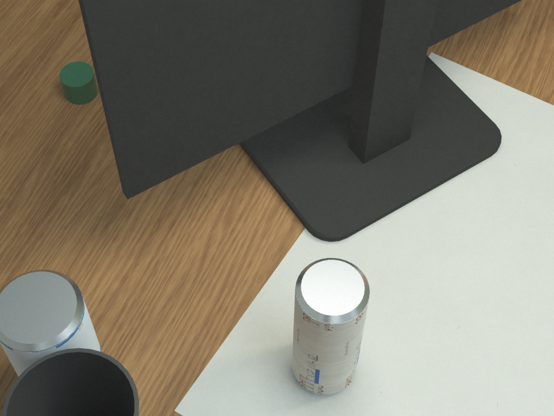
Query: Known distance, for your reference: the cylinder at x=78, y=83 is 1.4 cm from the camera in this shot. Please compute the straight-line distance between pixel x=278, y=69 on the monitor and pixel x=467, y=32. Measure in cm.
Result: 33 cm.
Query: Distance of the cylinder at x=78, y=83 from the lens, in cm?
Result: 1.4 cm can't be right. It looks like about 91 cm.
